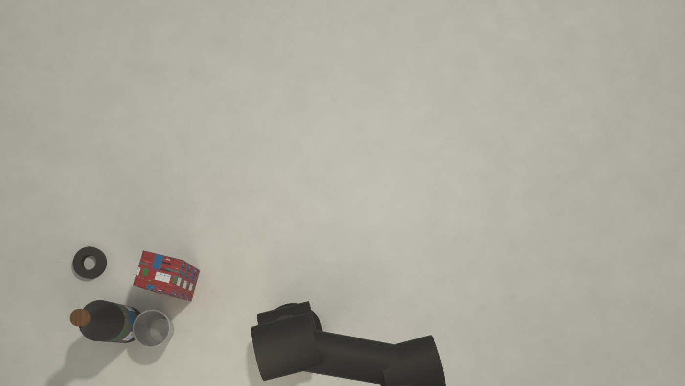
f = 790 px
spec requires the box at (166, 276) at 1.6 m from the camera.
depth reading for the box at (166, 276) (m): 1.5
